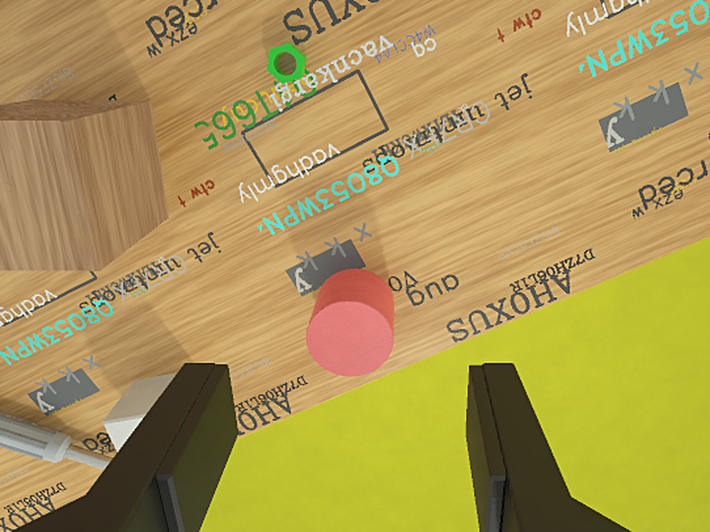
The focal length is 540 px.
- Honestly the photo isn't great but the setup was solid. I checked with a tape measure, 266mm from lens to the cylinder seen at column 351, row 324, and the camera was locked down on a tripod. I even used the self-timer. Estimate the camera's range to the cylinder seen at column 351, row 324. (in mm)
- 266mm
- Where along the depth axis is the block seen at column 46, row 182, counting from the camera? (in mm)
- 216mm
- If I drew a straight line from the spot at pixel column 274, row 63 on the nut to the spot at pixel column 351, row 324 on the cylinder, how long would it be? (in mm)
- 129mm
